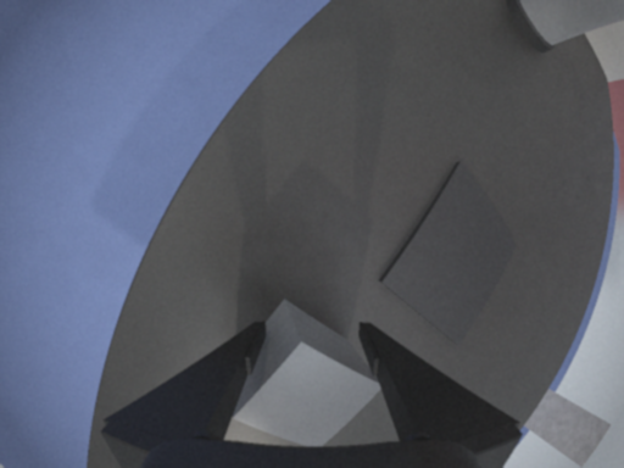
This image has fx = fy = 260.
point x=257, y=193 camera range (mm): 130
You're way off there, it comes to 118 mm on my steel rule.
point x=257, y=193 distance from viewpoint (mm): 118
